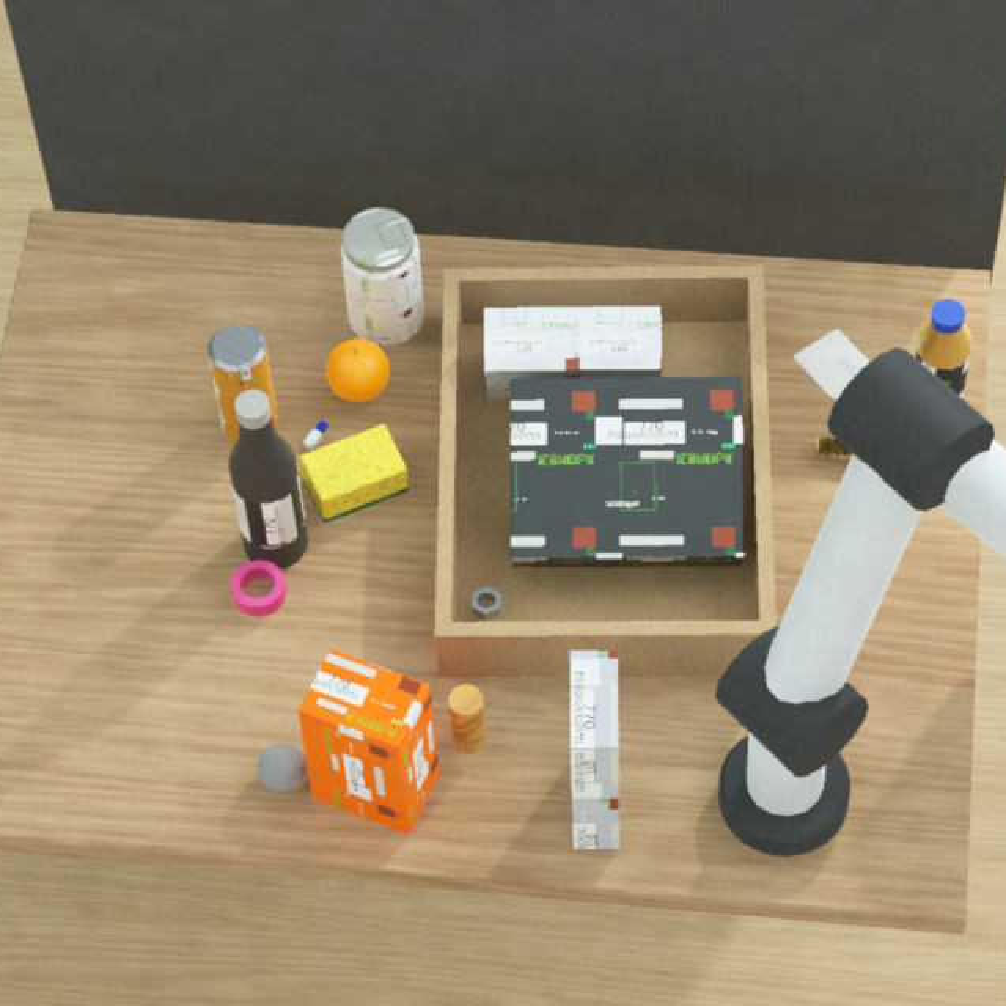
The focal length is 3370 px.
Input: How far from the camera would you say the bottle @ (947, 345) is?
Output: Roughly 306 centimeters.
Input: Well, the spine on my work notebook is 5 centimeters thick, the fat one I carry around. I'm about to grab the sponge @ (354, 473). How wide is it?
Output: 9 centimeters
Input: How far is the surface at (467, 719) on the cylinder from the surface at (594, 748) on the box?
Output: About 19 centimeters, straight-line.
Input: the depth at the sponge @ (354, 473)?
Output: 311 centimeters, roughly.
